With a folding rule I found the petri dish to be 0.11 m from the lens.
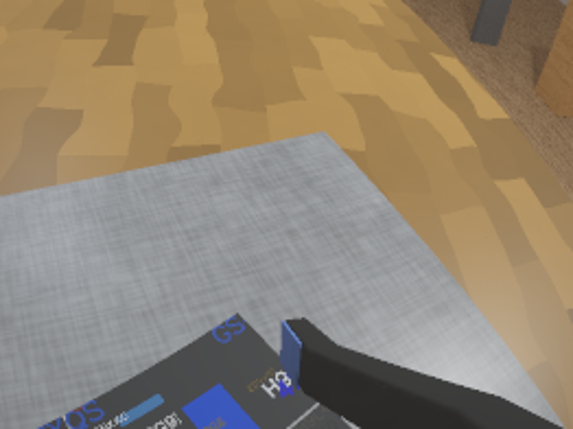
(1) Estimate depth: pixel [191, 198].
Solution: 0.267 m.
